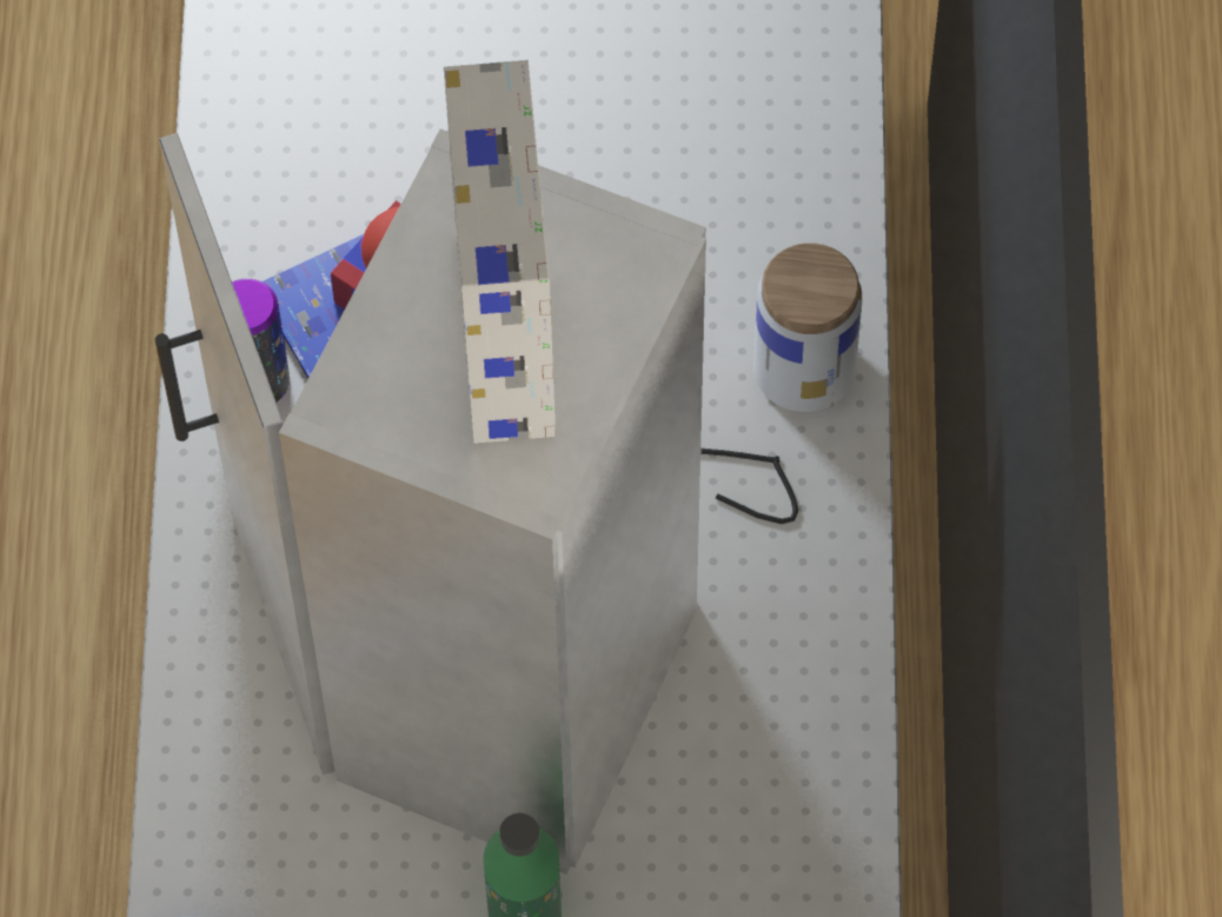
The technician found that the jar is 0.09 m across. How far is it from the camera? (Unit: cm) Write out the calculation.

Real size = 9.0 cm (your figure)
Edges: (756, 324), (858, 330)
Size in the image = √((858 - 756)² + (330 - 324)²) = 102 px
Focal length ≈ 4300 px
Depth = focal length × real size / size in the image = 4300 × 9.0 / 102 = 379.4 cm
